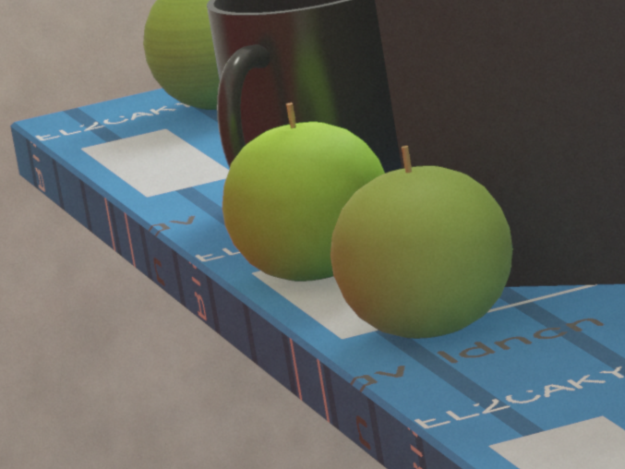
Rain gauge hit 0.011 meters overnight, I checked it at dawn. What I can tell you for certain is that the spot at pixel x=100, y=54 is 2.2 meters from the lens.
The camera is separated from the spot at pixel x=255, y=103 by 1.7 meters.
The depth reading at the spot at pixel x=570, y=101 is 1.5 meters.
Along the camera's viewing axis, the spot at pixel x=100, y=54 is 2.2 meters out.
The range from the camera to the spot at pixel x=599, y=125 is 1.5 meters.
